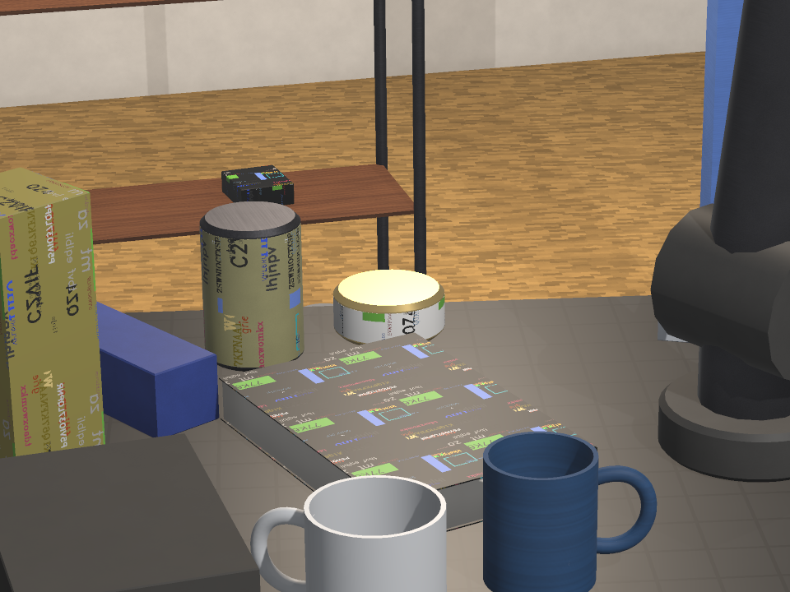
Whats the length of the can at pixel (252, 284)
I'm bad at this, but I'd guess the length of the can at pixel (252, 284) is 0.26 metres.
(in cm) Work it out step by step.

Depth ≈ 177.9 cm
Opposite edges: (249, 201), (254, 368)
Apparent size = √((254 - 249)² + (368 - 201)²) = 167 px
Focal length ≈ 2420 px
Physical size = depth × apparent size / focal length = 177.9 × 167 / 2420 = 12.3 cm
